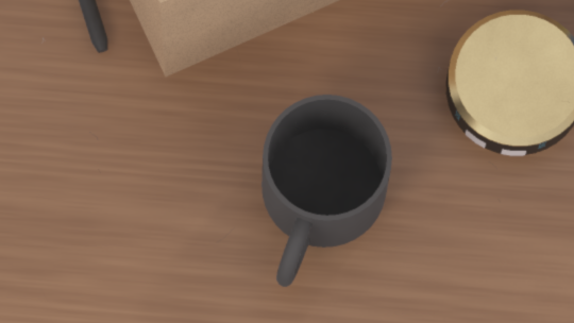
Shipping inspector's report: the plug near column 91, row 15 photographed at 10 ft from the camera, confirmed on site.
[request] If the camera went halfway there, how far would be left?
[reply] 5 ft.
